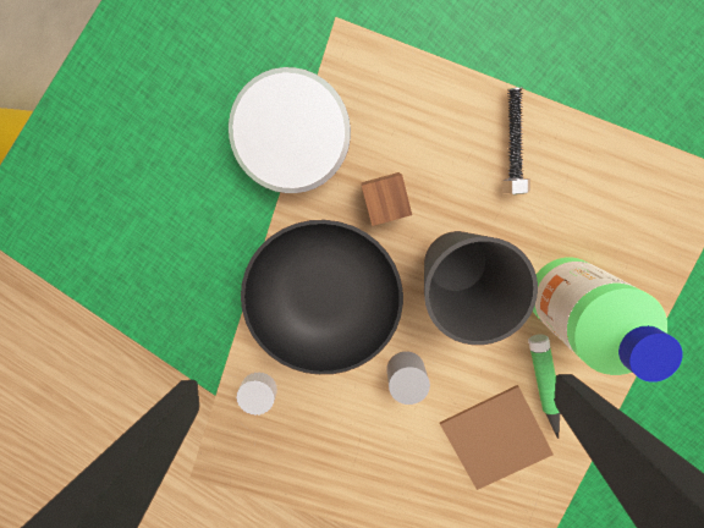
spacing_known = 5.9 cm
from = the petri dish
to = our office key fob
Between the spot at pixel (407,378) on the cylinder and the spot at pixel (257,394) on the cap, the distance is 12.4 cm.
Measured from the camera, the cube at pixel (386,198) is 36.4 cm away.
